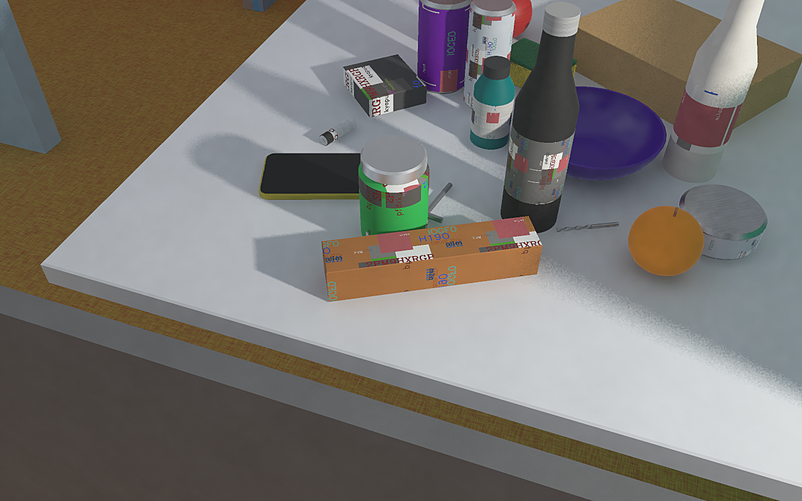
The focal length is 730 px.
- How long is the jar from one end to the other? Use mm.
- Around 93 millimeters
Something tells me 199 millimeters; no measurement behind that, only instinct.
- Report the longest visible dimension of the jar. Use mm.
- Around 93 millimeters
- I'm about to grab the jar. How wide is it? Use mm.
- Around 66 millimeters
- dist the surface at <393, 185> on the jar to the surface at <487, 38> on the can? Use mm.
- Around 275 millimeters
